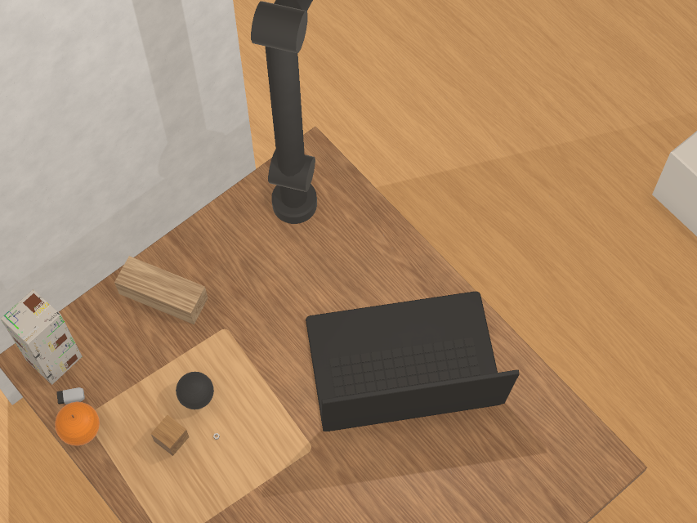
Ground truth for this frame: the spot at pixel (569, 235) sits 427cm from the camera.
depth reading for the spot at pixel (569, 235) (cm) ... 427
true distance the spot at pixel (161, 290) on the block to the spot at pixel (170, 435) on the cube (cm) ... 34
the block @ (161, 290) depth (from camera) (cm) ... 301
